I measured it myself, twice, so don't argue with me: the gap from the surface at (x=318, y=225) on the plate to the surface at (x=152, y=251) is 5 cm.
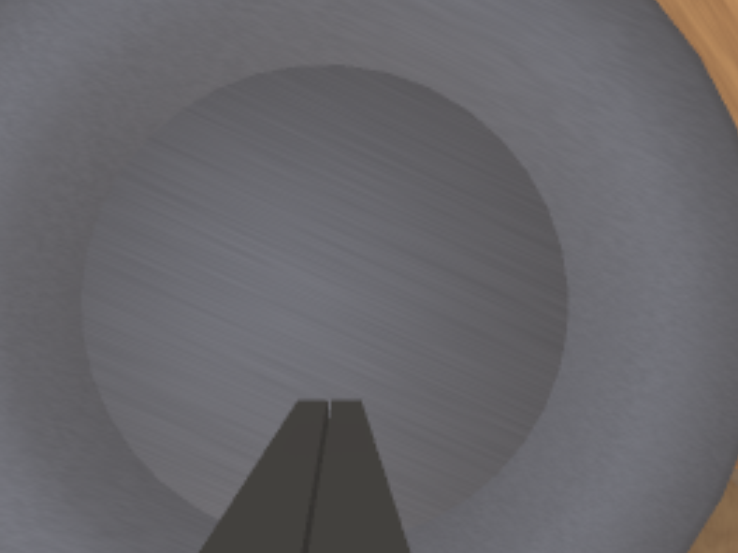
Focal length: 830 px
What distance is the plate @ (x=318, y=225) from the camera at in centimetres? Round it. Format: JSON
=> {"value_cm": 25}
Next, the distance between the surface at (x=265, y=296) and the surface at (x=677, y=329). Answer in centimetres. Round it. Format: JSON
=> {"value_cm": 12}
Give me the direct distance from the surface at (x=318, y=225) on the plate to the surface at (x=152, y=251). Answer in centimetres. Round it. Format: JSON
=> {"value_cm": 5}
